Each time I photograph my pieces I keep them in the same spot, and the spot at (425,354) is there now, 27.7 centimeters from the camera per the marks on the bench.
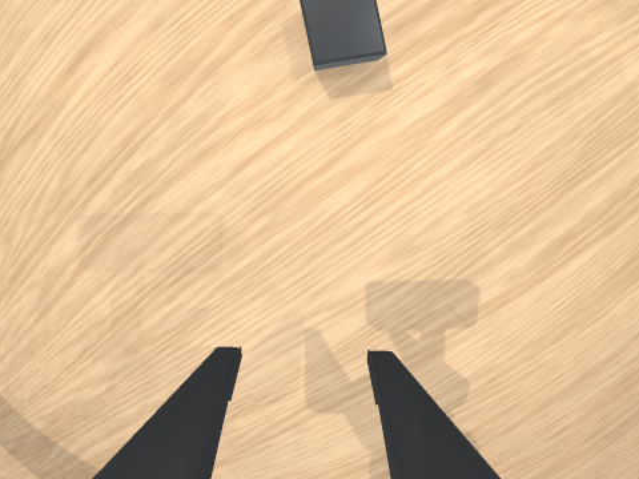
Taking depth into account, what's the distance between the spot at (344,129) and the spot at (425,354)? 16.7 centimeters
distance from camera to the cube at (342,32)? 17.4 centimeters
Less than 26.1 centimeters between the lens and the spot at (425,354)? No
